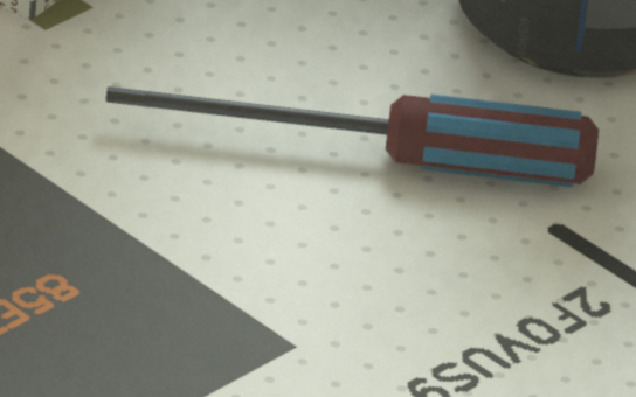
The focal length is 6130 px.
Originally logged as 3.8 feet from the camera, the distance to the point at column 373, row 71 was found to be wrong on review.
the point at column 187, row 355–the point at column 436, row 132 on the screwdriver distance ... 0.3 feet
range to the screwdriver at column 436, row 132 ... 5.2 feet
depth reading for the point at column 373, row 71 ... 5.3 feet
